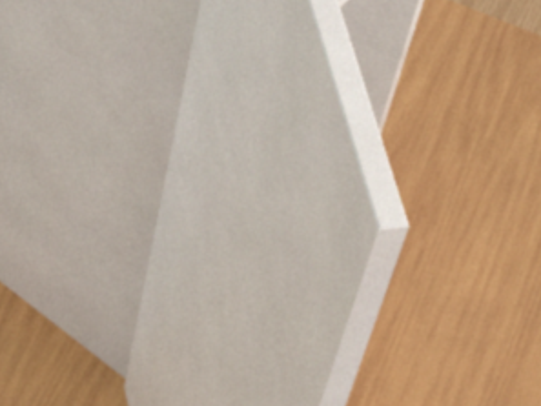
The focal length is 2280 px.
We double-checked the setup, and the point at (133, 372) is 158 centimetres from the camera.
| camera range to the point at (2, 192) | 158 centimetres |
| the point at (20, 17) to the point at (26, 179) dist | 16 centimetres |
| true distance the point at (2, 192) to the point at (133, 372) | 15 centimetres |
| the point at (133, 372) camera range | 158 centimetres |
